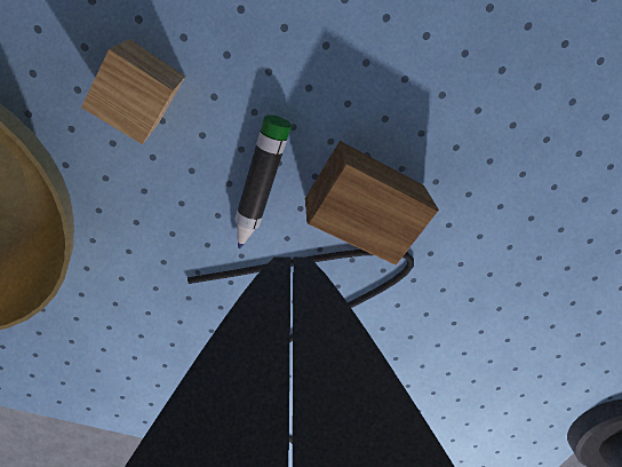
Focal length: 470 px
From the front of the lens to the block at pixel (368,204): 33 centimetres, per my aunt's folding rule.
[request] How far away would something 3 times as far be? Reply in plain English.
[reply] That would be 99 centimetres.
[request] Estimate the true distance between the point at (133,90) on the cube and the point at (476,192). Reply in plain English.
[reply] It comes to 26.5 centimetres.
